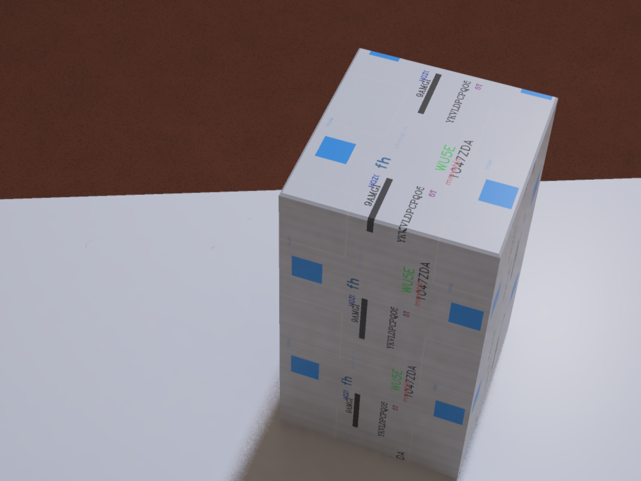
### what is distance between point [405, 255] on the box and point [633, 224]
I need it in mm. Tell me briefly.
Just about 195 millimeters.

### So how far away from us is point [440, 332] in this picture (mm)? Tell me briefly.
Approximately 388 millimeters.

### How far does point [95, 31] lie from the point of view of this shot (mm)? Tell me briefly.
The depth is 1628 millimeters.

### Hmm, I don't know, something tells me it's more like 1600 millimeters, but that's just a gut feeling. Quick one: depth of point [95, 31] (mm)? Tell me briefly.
1628 millimeters or so.

